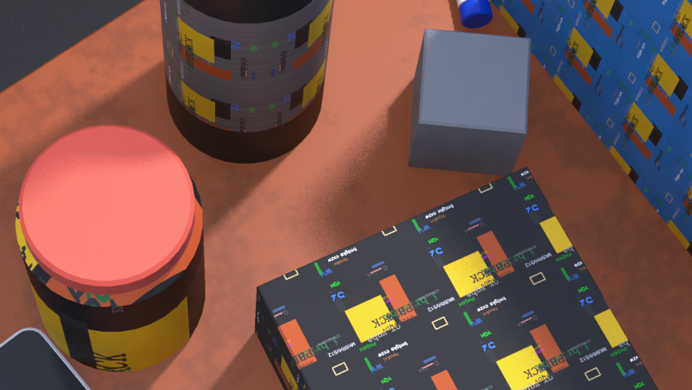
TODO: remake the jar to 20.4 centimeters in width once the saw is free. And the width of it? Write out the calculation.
Distance ≈ 79.2 cm
Edges: (28, 274), (202, 221)
Apparent size = √((202 - 28)² + (274 - 221)²) = 182 px
Focal length ≈ 1670 px
True size = distance × apparent size / focal length = 79.2 × 182 / 1670 = 8.6 cm
